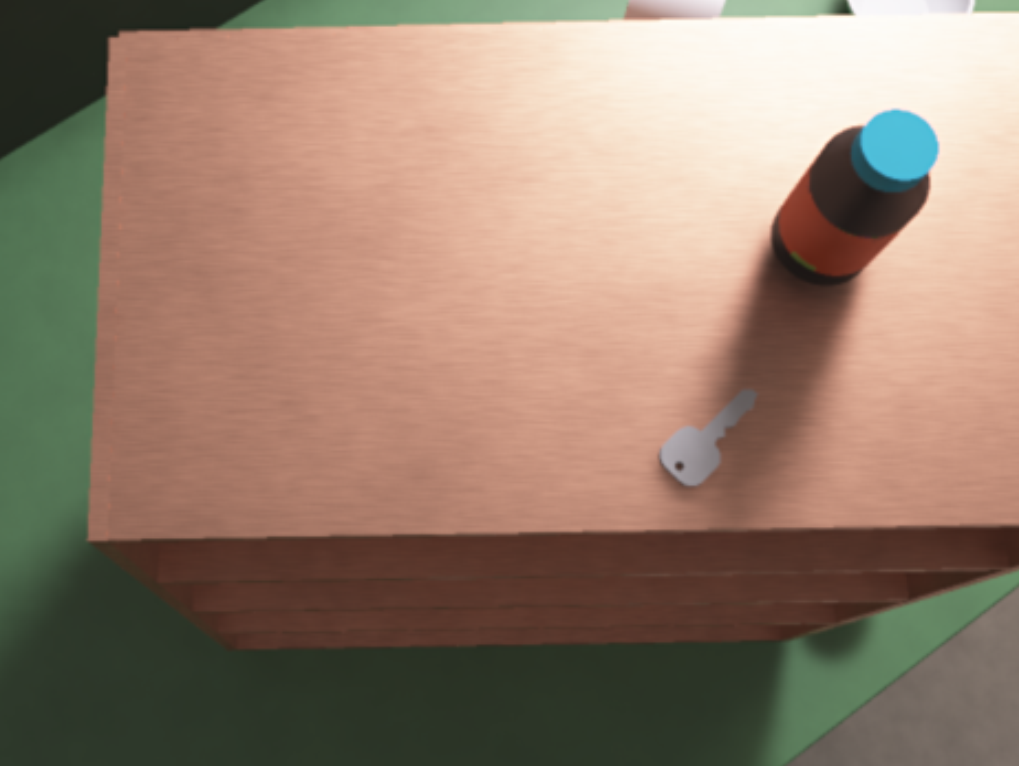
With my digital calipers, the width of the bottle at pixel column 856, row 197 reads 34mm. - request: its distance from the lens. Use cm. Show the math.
Physical span = 3.4 cm, as given
Endpoints: (816, 154), (897, 235)
Span in the image = sqrt((897 - 816)**2 + (235 - 154)**2) = 115 px
Focal length ~ 1470 px
Distance from the camera = focal length * physical span / span in the image = 1470 * 3.4 / 115 = 43.5 cm
